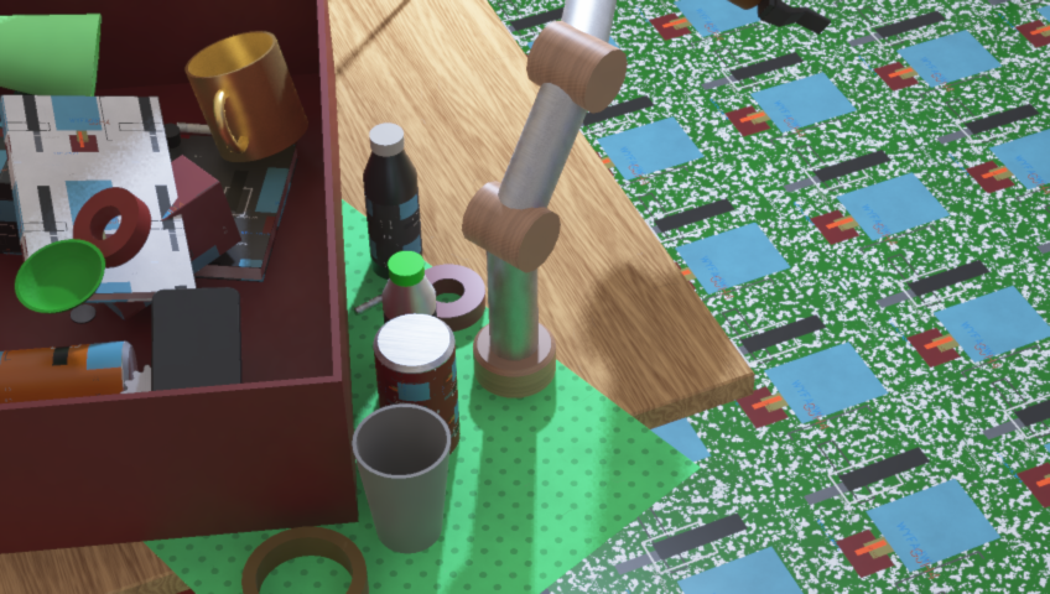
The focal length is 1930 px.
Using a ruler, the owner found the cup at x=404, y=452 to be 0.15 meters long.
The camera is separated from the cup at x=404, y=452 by 1.9 meters.
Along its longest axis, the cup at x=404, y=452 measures 0.15 meters.
